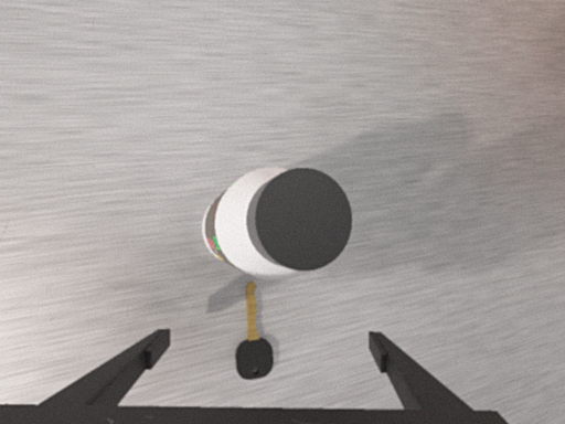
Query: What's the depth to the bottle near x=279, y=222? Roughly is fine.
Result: The depth is 0.1m.
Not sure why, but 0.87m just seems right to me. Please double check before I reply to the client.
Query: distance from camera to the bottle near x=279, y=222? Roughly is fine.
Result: Approximately 0.1m.
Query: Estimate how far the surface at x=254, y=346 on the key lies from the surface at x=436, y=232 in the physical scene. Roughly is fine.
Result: Close to 0.14m.
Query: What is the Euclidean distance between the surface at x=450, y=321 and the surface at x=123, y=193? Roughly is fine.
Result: That's roughly 0.22m.
